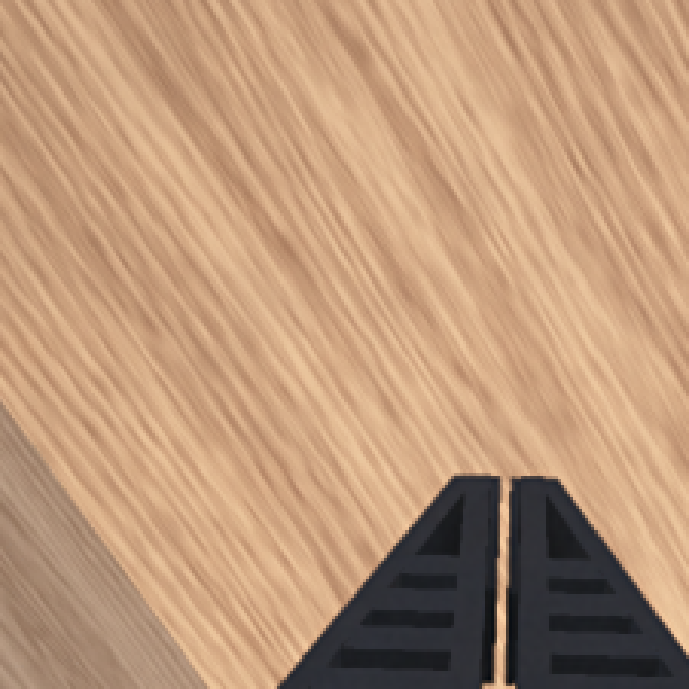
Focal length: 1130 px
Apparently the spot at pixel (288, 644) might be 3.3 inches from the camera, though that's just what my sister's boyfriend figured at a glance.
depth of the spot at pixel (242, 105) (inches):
13.4
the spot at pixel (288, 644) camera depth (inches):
15.8
